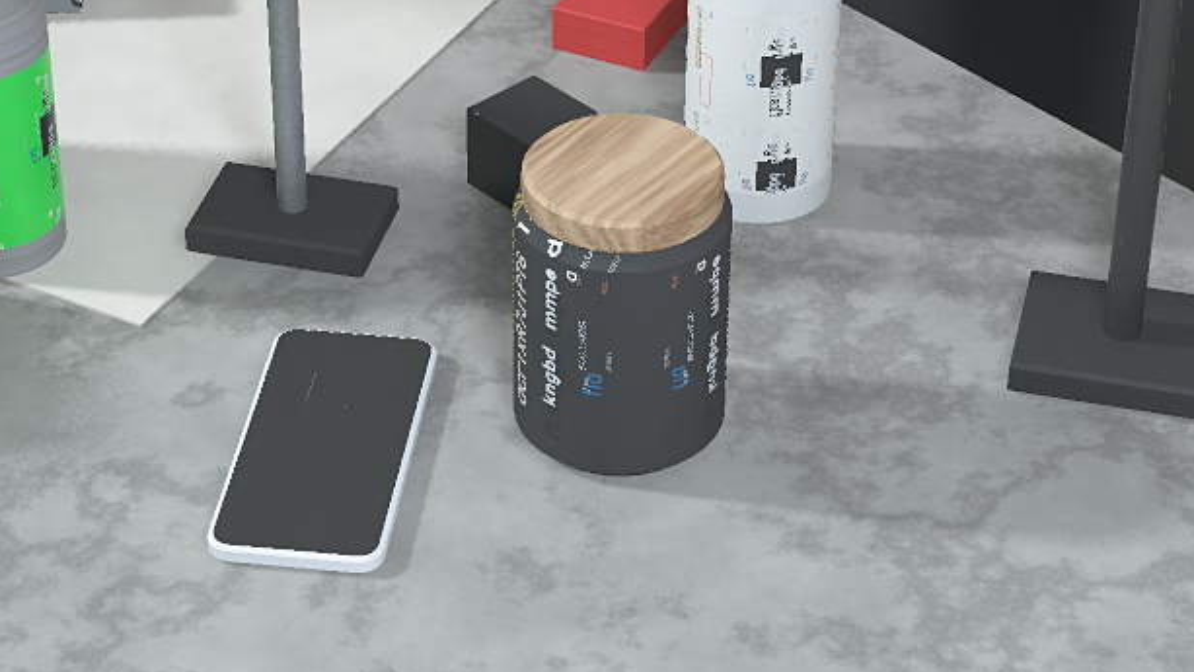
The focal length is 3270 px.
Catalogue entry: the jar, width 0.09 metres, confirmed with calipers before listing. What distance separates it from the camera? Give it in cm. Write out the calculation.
Physical size = 9.0 cm (as stated)
Endpoints: (513, 294), (729, 294)
Apparent size = 729 - 513 = 216 px
Depth = focal length * physical size / apparent size = 3270 * 9.0 / 216 = 136.2 cm
